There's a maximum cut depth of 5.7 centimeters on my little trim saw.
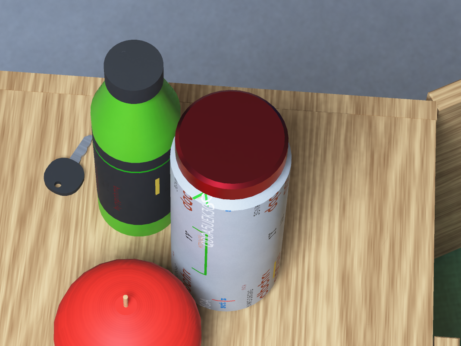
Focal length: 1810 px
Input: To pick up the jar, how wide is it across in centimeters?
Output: About 5.9 centimeters
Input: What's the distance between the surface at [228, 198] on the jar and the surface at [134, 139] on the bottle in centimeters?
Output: About 7.3 centimeters
